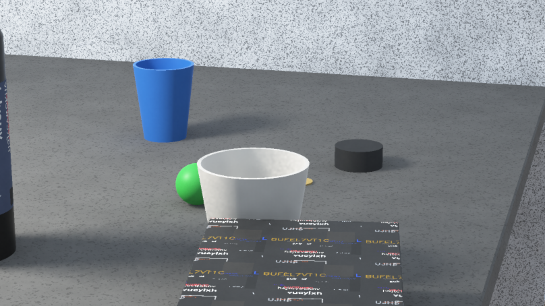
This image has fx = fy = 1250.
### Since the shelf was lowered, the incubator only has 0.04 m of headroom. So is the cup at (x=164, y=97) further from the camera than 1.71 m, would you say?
no

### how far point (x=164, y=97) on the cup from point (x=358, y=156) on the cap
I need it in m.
0.24 m

